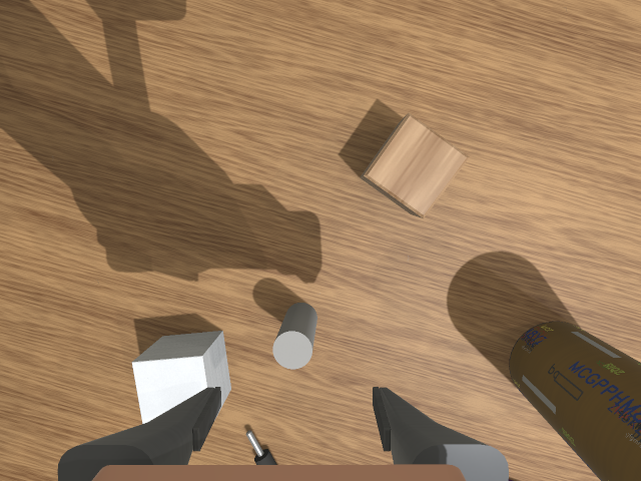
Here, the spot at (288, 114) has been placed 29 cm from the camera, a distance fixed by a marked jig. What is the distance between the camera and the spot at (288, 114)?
29 cm.
